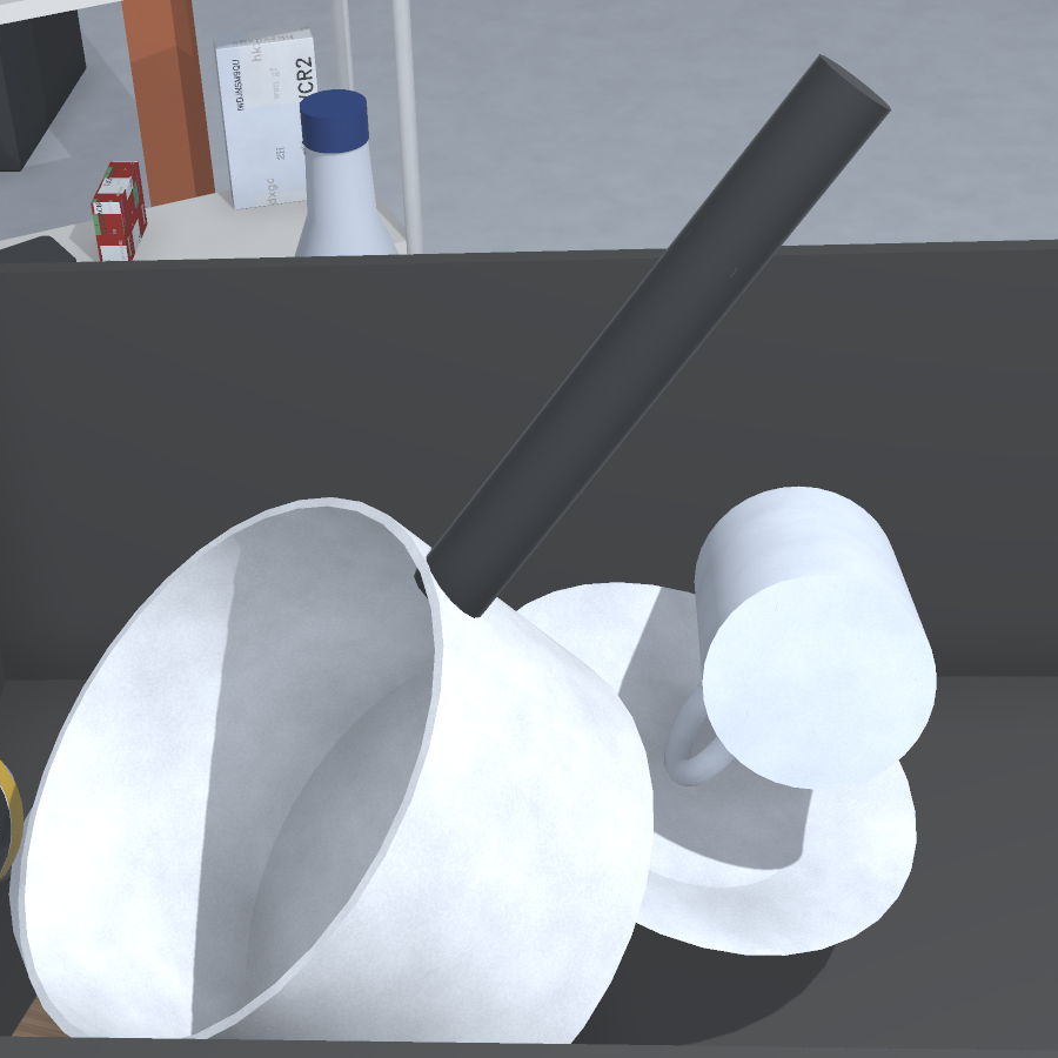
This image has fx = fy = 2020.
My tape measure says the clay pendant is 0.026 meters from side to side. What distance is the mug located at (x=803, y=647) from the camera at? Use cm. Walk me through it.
Real span ≈ 8.0 cm
Edges: (698, 628), (935, 668)
Span in the image = √((935 − 698)² + (668 − 628)²) = 240 px
Depth = focal length × real span ÷ span in the image = 2020 × 8.0 ÷ 240 = 67.3 cm
